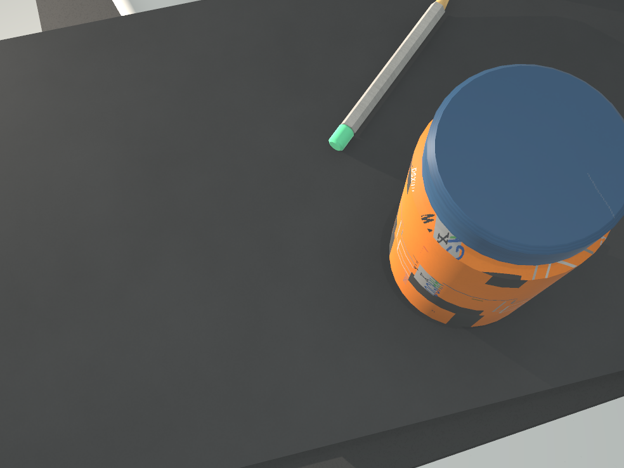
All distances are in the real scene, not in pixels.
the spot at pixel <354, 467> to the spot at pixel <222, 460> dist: 355 mm
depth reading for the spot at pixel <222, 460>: 249 mm
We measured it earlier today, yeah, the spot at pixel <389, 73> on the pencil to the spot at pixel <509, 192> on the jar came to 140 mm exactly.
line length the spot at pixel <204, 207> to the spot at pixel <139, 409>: 90 mm
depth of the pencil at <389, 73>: 282 mm
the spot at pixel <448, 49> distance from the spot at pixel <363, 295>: 131 mm
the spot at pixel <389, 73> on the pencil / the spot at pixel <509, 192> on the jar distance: 140 mm
